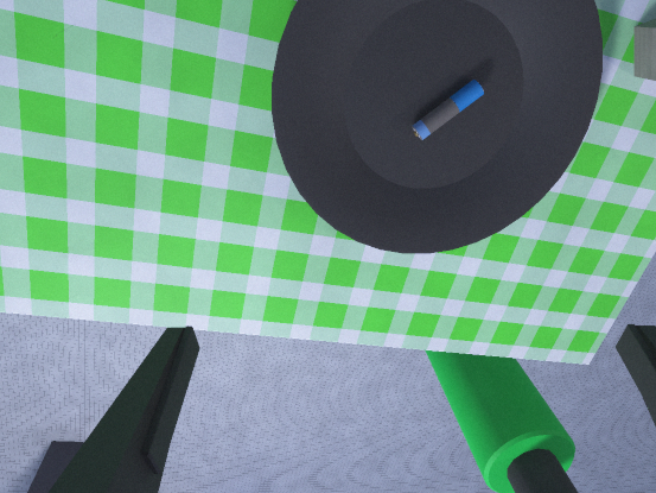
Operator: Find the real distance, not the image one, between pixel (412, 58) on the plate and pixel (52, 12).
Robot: About 18.6 cm
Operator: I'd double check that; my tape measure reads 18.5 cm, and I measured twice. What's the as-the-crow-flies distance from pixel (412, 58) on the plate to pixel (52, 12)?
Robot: 18.5 cm
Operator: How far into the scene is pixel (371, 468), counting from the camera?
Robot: About 188 cm
